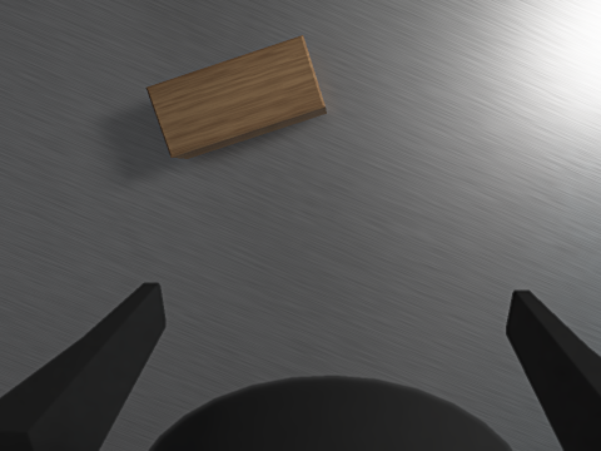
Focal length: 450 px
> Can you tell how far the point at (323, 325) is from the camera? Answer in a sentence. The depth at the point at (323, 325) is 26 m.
It looks closer to 25.8cm, so I'd double-check that 26 m.
